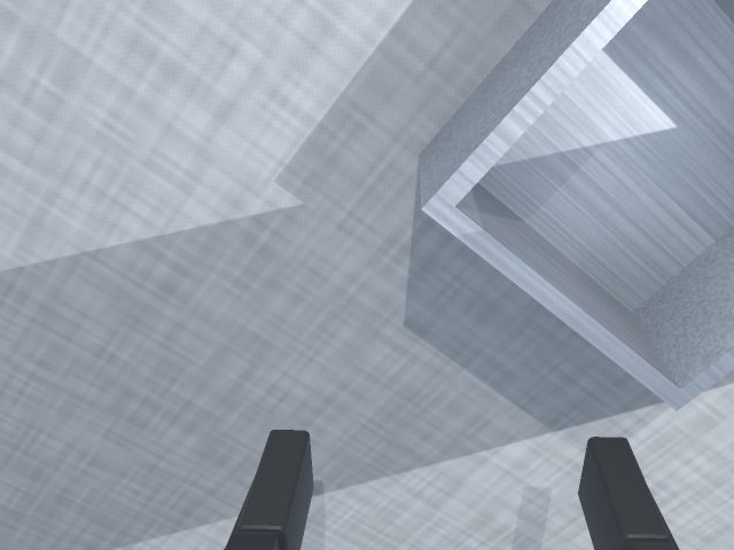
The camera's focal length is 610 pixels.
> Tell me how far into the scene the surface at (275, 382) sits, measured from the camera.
216 mm.
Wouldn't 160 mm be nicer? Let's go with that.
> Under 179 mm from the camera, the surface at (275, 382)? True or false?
False.
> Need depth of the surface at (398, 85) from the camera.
165 mm.
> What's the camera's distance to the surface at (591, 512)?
153 mm.
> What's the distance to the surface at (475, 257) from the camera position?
188 mm.
